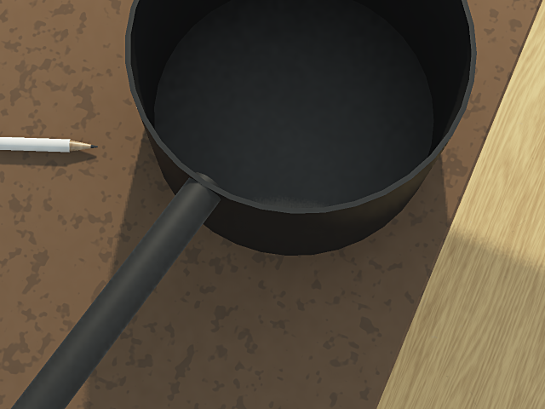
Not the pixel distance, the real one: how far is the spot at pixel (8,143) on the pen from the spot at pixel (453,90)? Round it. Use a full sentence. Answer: The Euclidean distance from the spot at pixel (8,143) on the pen to the spot at pixel (453,90) measures 11 inches.
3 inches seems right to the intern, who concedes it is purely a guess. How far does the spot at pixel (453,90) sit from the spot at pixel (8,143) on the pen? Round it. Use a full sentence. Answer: The direct distance between the spot at pixel (8,143) on the pen and the spot at pixel (453,90) works out to 11 inches.
